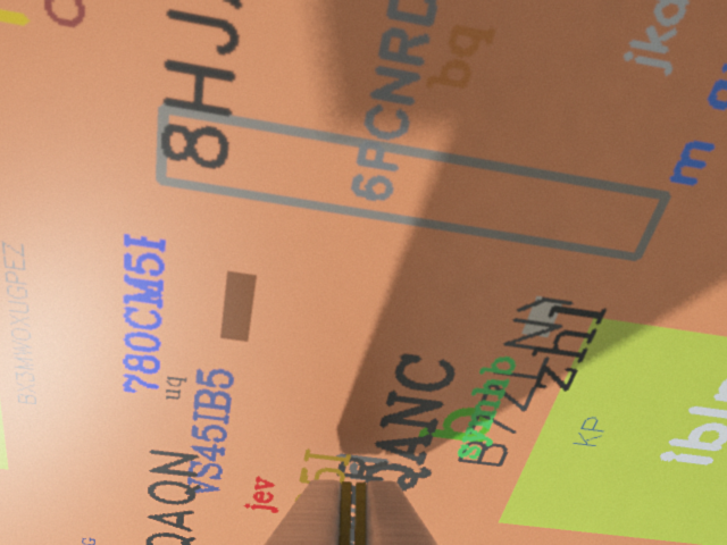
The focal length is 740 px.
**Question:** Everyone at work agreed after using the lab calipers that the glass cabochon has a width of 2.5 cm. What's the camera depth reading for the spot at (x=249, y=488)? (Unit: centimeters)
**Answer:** 14 cm.

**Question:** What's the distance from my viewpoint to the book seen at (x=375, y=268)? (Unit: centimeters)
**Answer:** 11.2 cm.

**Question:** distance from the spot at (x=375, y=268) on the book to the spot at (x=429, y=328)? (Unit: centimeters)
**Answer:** 1.5 cm.

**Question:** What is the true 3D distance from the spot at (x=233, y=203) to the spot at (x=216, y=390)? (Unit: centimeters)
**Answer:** 3.7 cm.

